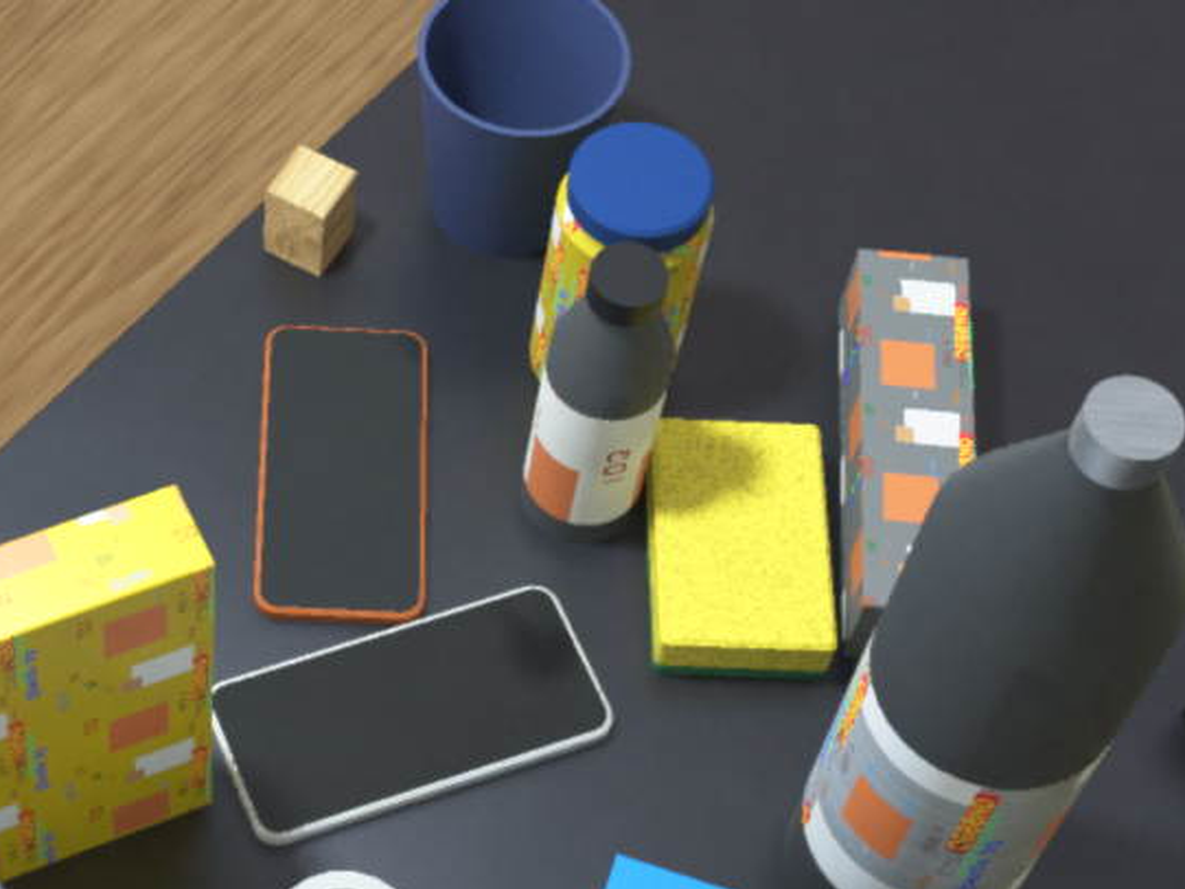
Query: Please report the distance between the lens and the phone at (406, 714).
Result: 109 cm.
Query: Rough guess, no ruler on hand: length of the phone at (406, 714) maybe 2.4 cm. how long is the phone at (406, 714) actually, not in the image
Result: 15.3 cm.
